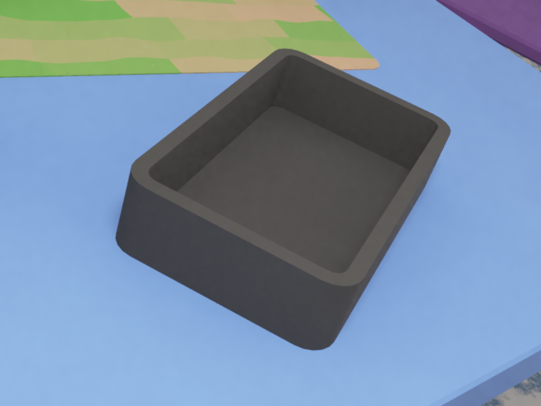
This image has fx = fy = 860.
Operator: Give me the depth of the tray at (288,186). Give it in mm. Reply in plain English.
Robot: 459mm from the camera.
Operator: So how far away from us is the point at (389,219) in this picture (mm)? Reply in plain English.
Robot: The camera is 397mm from the point at (389,219).
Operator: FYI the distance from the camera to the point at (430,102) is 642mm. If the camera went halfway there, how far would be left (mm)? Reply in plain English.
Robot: Going by the figure you gave, it's 321mm.
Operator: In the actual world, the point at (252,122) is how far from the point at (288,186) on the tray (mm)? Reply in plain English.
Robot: 64mm
